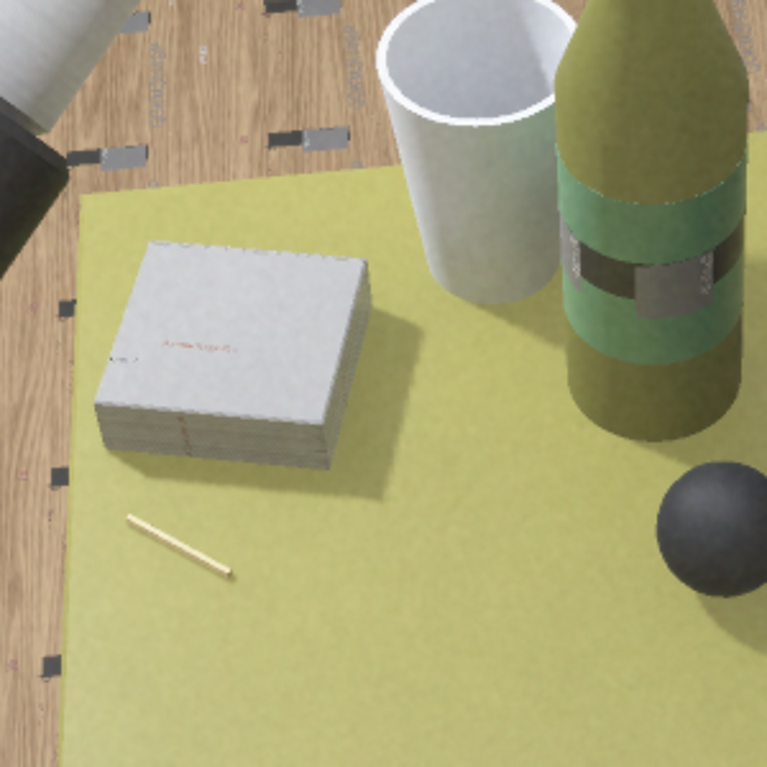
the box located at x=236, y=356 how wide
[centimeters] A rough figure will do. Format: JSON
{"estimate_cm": 8}
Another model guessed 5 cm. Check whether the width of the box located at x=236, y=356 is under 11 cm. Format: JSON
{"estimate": true}
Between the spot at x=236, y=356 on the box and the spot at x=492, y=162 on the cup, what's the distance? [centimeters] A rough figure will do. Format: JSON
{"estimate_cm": 11}
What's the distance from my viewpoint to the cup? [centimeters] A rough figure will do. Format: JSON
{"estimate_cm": 88}
